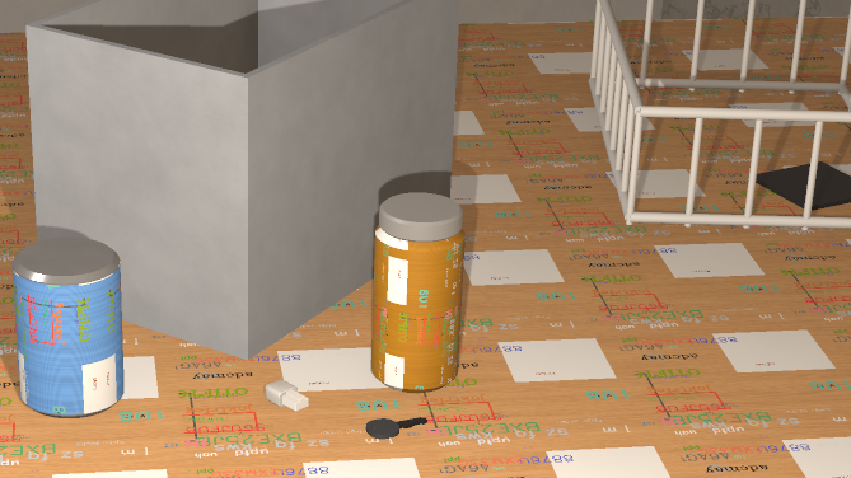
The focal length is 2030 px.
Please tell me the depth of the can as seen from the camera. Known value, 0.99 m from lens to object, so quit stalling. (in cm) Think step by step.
Distance = 99.0 cm, as given
Answer: 99.0 cm
